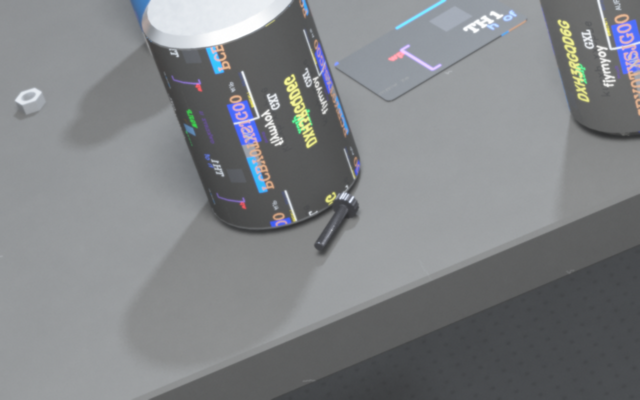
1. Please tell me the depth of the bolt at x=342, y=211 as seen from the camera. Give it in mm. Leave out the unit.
1096
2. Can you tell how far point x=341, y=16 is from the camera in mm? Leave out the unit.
1251
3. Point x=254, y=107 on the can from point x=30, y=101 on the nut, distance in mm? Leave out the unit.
224
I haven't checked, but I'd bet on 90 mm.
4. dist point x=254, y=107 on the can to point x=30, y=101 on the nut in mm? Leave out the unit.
224
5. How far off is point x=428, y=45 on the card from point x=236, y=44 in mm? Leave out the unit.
177
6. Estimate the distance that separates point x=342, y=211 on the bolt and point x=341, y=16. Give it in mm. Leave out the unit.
185
